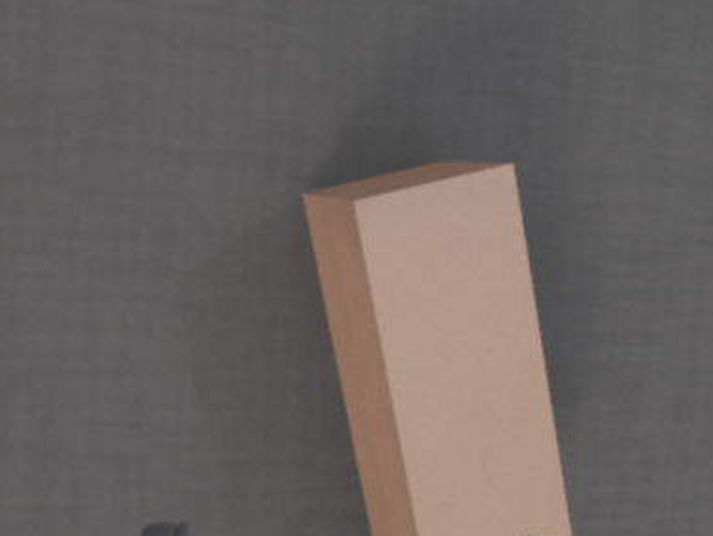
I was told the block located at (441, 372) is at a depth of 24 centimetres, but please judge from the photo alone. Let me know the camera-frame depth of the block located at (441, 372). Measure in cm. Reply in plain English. Estimated at 21.8 centimetres.
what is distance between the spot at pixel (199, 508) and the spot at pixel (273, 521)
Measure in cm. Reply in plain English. Around 1.9 centimetres, point to point.
